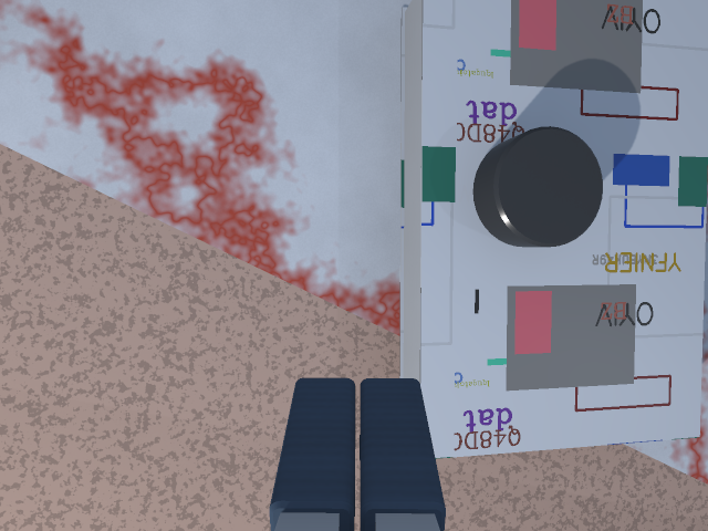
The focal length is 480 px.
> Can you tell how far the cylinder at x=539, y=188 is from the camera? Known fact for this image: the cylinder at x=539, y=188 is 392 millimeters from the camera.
392 millimeters
